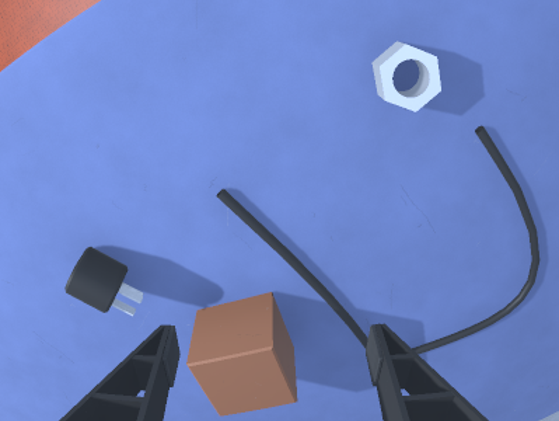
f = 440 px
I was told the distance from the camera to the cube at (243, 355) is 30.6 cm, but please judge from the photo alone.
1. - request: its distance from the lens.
About 24.6 cm.
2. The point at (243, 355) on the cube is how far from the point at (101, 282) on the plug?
Around 9.6 cm, point to point.
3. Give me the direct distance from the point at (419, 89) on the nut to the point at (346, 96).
Straight line: 4.1 cm.
